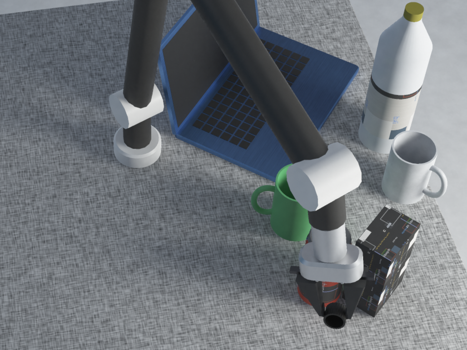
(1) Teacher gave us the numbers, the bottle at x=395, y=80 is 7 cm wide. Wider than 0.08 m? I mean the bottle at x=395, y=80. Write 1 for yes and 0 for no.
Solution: 0
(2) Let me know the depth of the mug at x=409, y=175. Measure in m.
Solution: 1.44 m.
